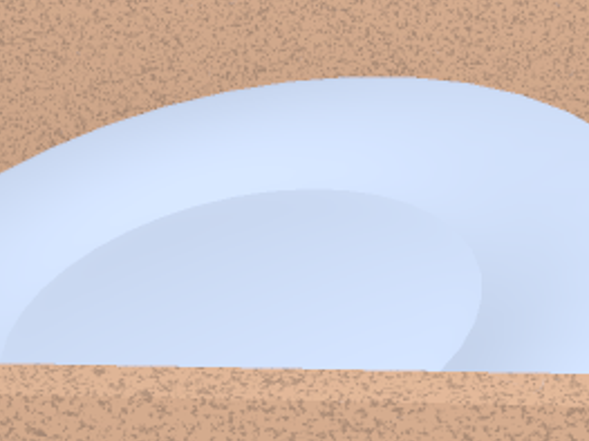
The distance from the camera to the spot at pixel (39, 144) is 68 cm.
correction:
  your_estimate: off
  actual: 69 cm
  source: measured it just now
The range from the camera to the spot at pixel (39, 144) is 69 cm.
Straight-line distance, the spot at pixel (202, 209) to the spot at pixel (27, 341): 8 cm.
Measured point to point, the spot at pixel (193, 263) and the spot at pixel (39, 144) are 13 cm apart.
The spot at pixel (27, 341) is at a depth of 57 cm.
